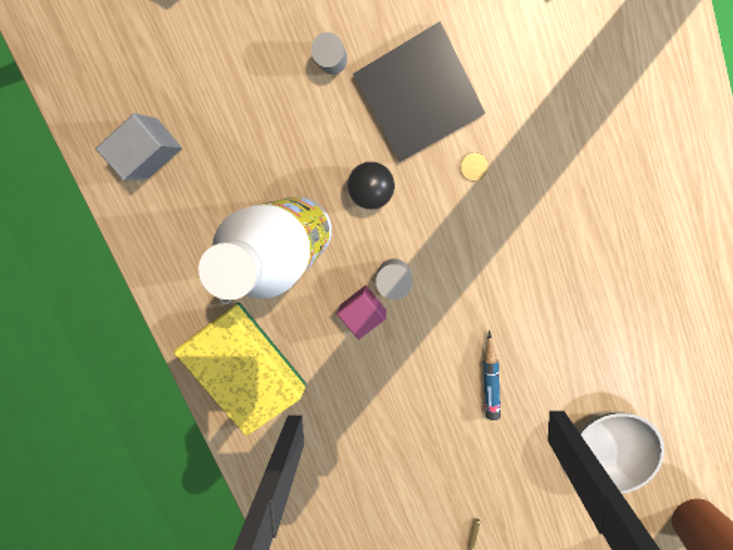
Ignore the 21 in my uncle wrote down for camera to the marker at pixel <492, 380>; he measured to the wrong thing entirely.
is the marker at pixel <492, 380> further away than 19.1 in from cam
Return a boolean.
false
